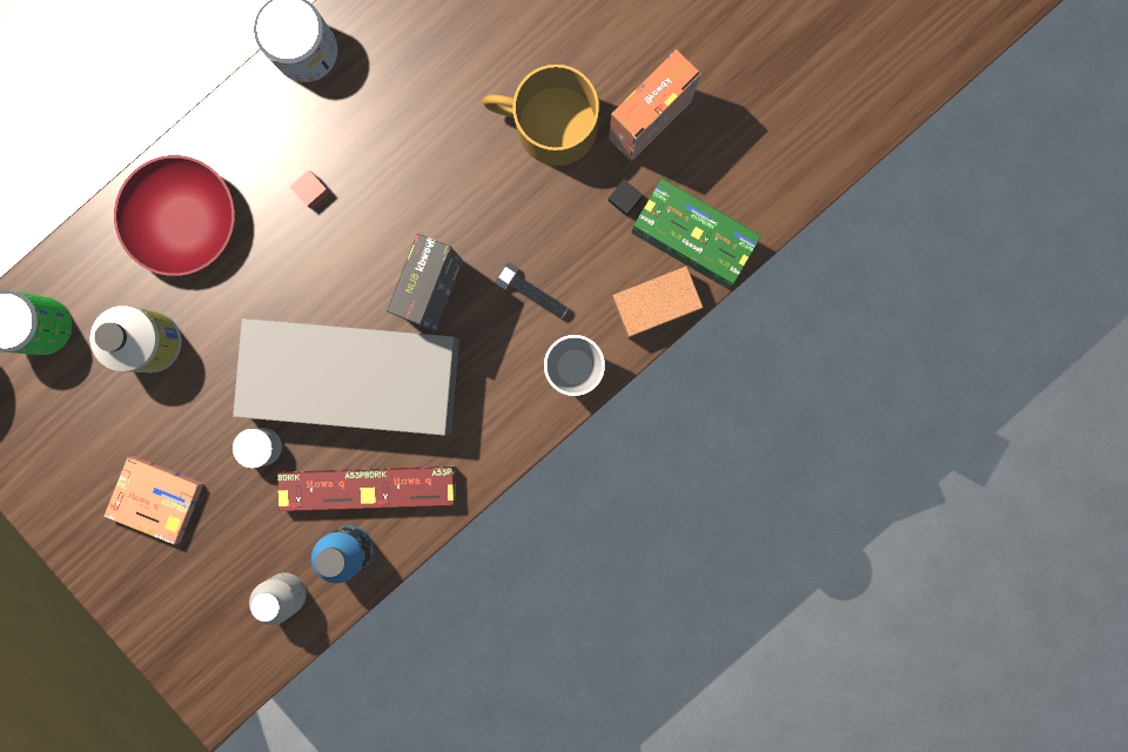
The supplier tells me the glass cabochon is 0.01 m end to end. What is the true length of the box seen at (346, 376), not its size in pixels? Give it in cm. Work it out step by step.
Distance ≈ 170.5 cm
Edges: (238, 367), (454, 386)
Span in the image = √((454 − 238)² + (386 − 367)²) = 217 px
Focal length ≈ 1580 px
True span = distance × span in the image ÷ focal length = 170.5 × 217 ÷ 1580 = 23.4 cm
